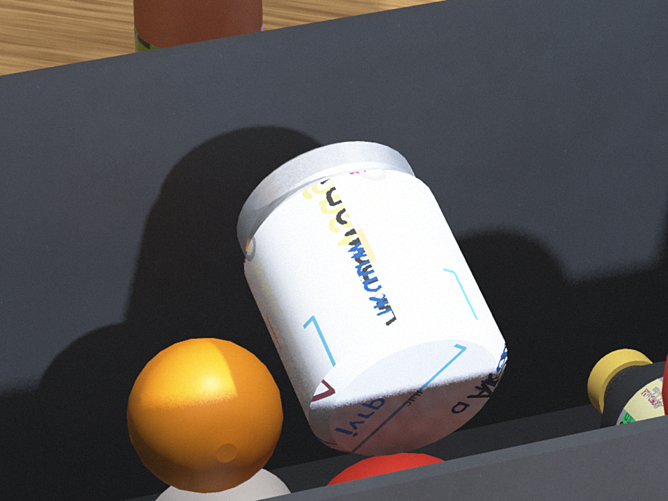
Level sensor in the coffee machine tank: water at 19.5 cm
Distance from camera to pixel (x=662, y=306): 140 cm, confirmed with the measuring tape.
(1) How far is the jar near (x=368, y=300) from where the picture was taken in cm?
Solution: About 117.5 centimetres
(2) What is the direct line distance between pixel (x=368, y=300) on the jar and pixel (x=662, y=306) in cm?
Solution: About 25.6 centimetres
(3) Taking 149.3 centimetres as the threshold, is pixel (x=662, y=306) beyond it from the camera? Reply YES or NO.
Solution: NO
